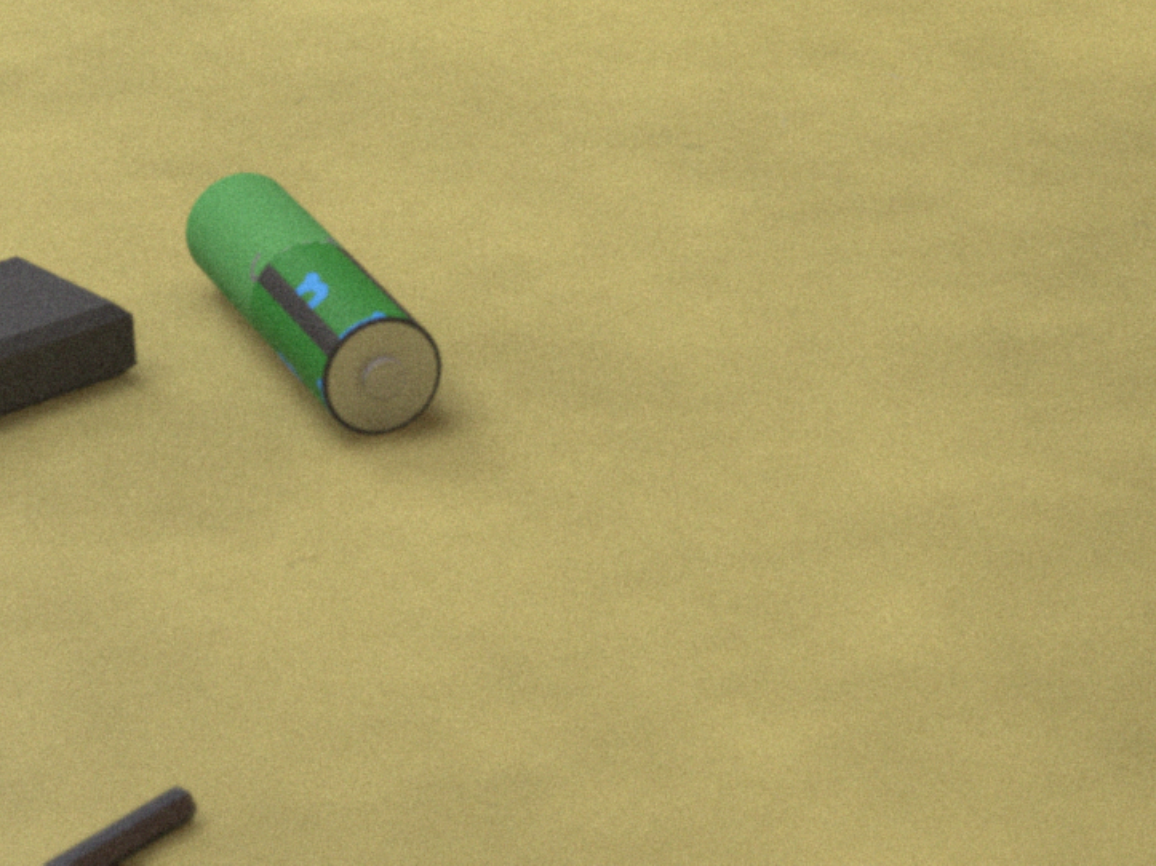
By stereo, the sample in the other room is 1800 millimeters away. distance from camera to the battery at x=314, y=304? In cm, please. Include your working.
Physical size ≈ 1.8 cm
Edges: (268, 346), (355, 259)
Size in the image = √((355 − 268)² + (346 − 259)²) = 123 px
Focal length ≈ 3680 px
Distance from the camera = focal length × physical size / size in the image = 3680 × 1.8 / 123 = 53.9 cm
